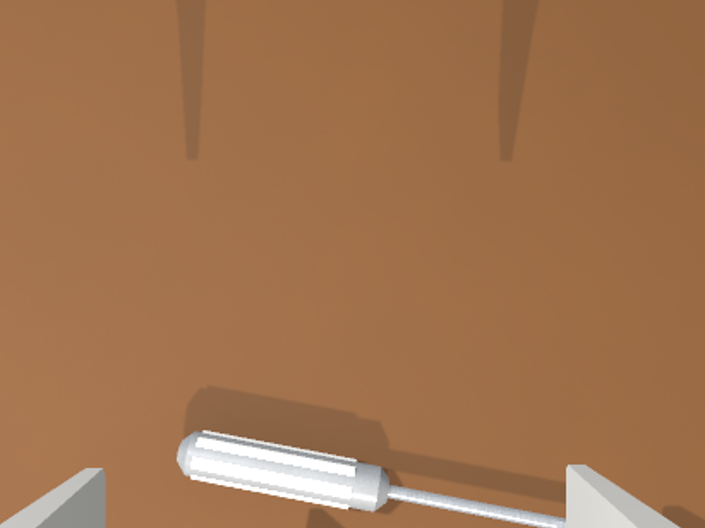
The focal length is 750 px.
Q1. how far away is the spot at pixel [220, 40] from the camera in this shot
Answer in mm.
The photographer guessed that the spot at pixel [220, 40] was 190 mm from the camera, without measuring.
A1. around 253 mm

